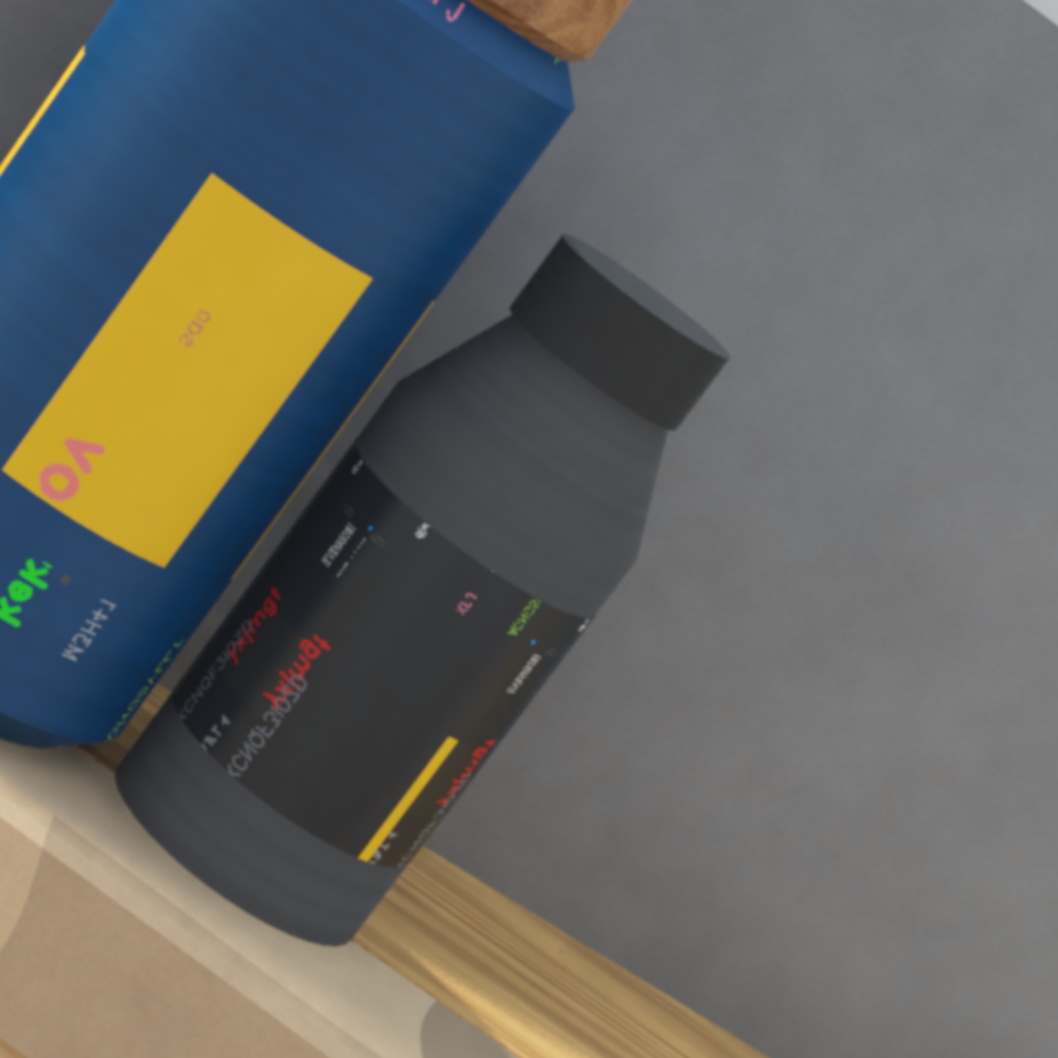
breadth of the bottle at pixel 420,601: 4.3 cm
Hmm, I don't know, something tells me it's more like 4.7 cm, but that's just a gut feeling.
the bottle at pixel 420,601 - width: 4.3 cm
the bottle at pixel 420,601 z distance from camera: 49.5 cm
